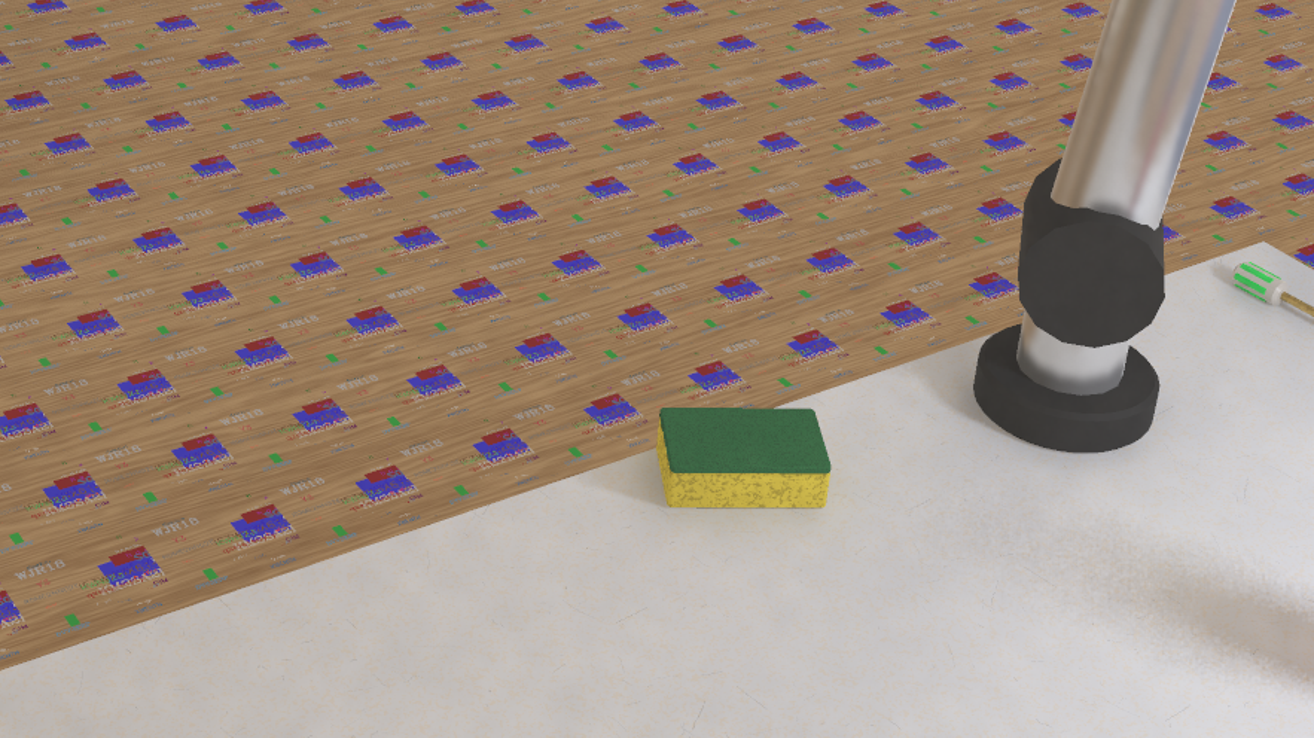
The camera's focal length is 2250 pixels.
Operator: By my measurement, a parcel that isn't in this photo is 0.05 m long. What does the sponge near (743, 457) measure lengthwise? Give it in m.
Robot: 0.12
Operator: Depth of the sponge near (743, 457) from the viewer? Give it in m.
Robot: 1.56
